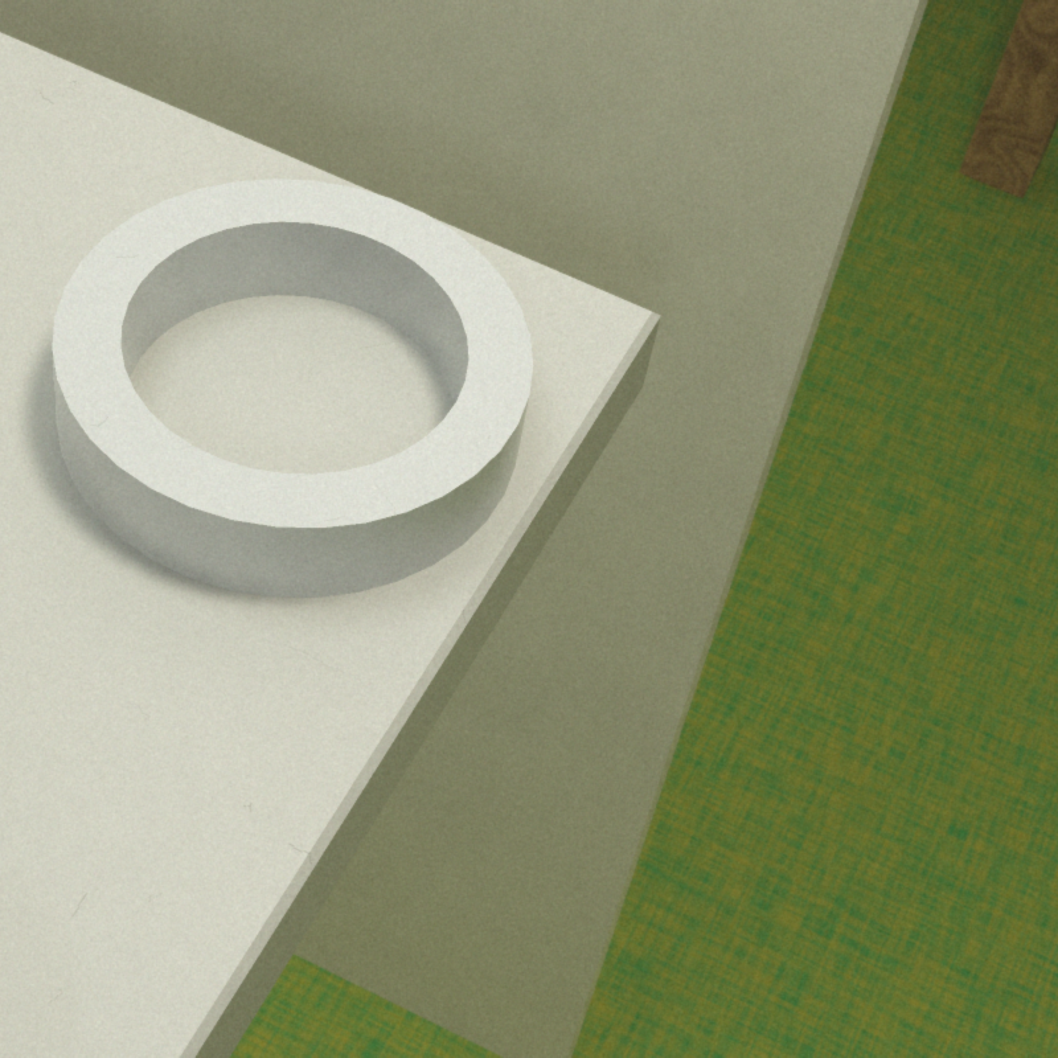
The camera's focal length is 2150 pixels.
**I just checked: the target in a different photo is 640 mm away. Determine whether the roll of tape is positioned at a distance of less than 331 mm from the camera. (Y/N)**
N

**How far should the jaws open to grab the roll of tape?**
About 102 mm across.

